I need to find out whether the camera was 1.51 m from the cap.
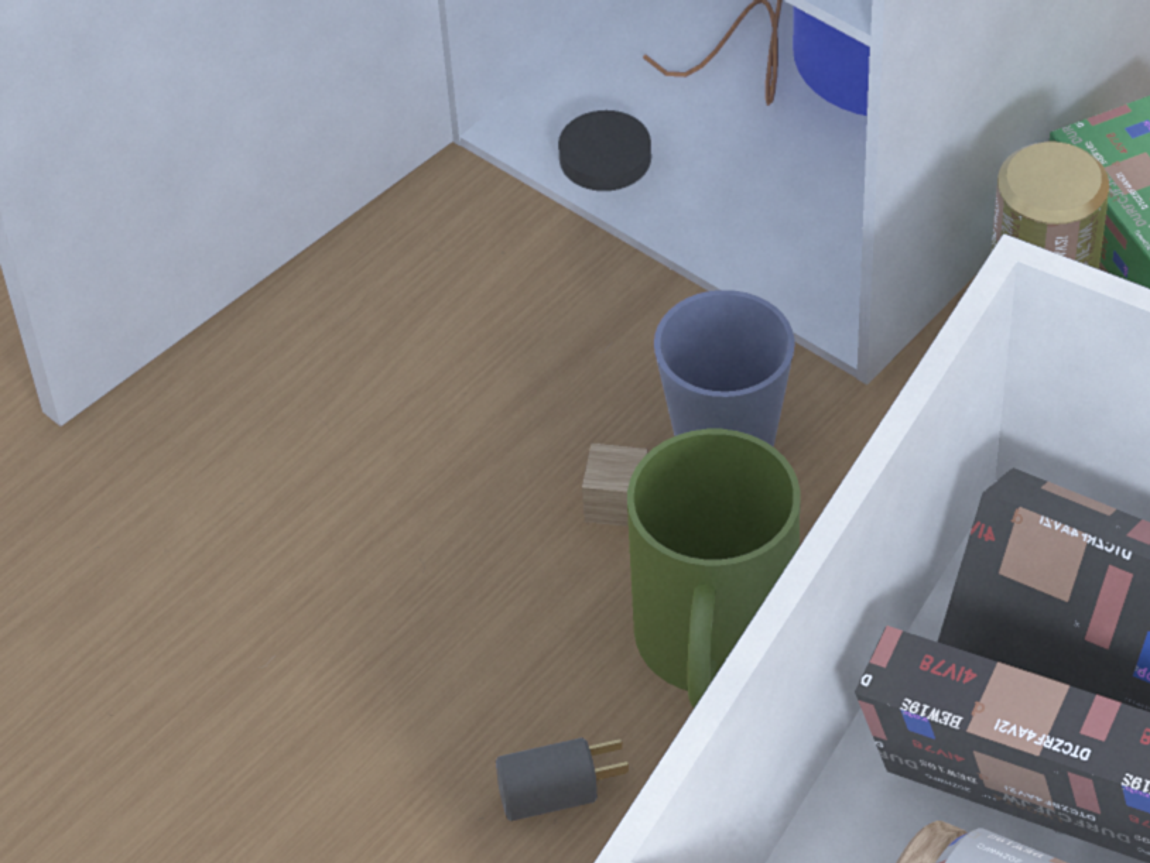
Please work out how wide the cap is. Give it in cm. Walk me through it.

Depth ≈ 165.4 cm
Opposite edges: (558, 151), (650, 151)
Apparent size = 650 − 558 = 92 px
Focal length ≈ 3110 px
Actual size = depth × apparent size ÷ focal length = 165.4 × 92 ÷ 3110 = 4.9 cm
